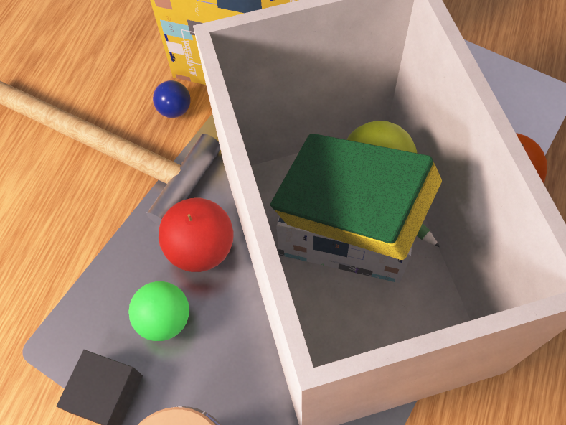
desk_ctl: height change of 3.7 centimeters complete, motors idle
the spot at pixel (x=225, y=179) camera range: 68.9 centimeters
